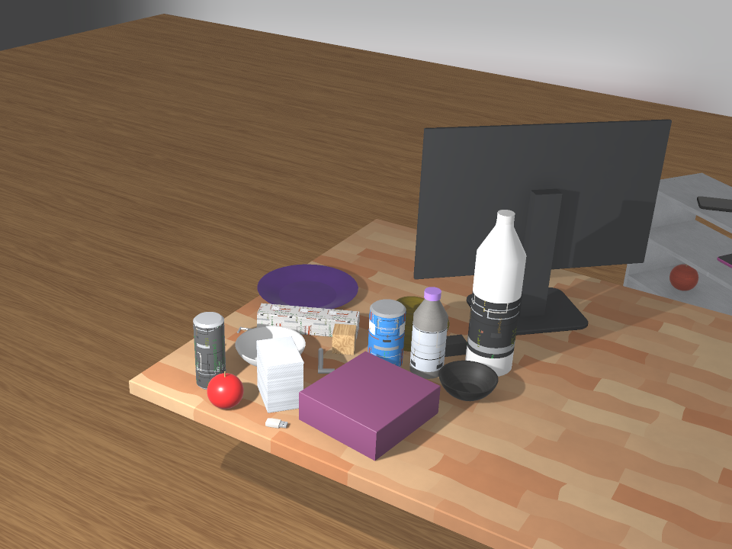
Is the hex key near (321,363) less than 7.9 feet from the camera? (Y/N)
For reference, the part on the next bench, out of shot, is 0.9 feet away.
Y
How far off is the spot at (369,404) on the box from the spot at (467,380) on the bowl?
0.8 feet
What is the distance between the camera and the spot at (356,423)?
4.8 feet
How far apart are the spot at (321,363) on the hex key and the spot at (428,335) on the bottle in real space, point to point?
0.7 feet
